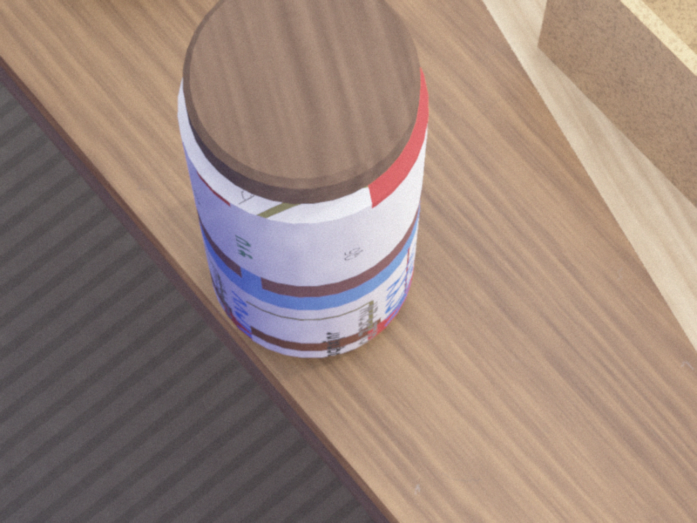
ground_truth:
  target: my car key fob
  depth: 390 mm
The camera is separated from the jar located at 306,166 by 487 mm.
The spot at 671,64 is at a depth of 586 mm.
